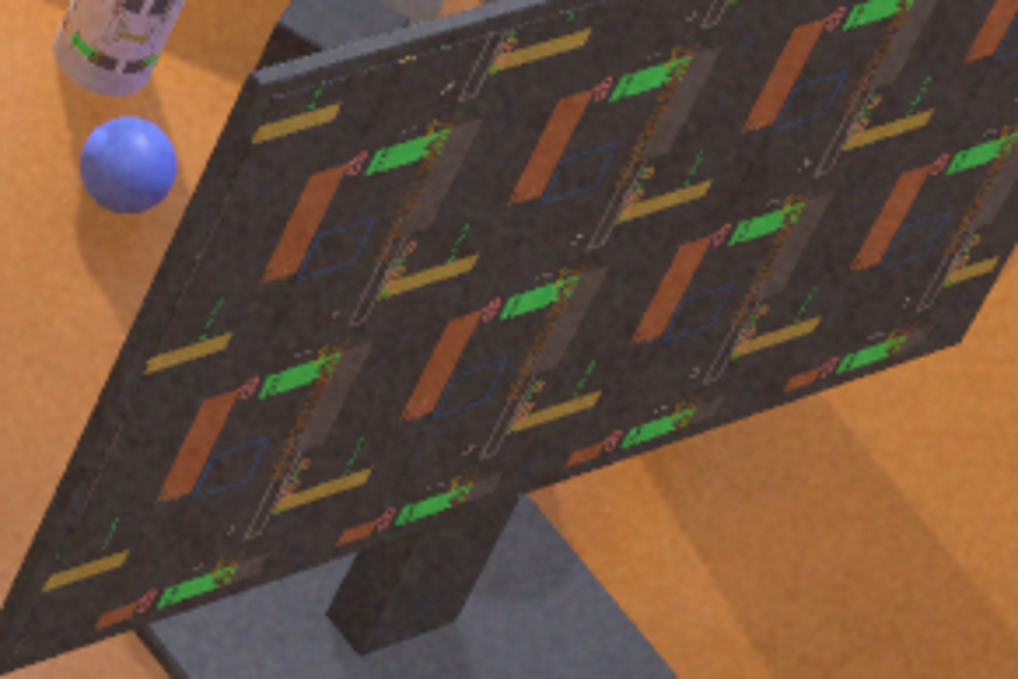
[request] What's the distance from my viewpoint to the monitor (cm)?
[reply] 326 cm.
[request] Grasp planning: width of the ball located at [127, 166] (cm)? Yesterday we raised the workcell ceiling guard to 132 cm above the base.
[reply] 4 cm.
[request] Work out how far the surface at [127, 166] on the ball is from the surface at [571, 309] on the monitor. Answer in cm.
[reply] 34 cm.
